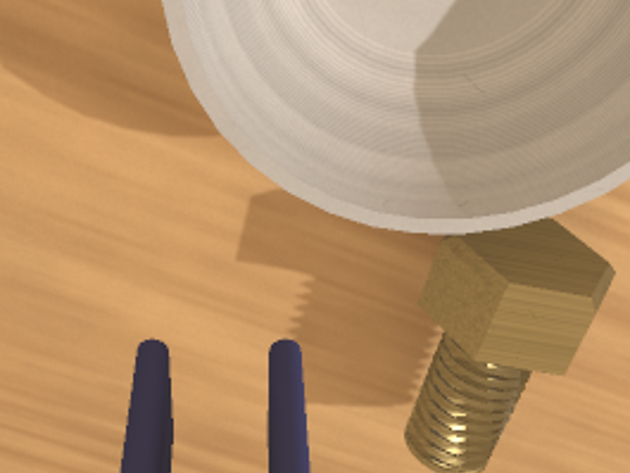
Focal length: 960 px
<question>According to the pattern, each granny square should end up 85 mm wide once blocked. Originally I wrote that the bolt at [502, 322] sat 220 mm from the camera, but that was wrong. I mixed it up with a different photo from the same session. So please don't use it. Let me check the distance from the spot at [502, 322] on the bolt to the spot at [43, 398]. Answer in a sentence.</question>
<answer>Measured in 3D, the distance from the spot at [502, 322] on the bolt to the spot at [43, 398] is 112 mm.</answer>
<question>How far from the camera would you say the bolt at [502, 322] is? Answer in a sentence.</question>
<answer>The camera is separated from the bolt at [502, 322] by 181 mm.</answer>
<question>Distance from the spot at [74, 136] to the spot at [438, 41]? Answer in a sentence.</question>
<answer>The spot at [438, 41] and the spot at [74, 136] are 73 mm apart.</answer>
